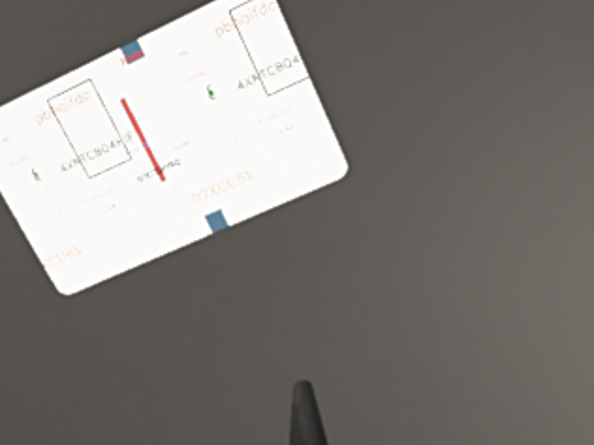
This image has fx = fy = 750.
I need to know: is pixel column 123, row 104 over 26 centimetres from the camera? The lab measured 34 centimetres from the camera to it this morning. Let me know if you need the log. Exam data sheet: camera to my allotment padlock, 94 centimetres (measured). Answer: Yes
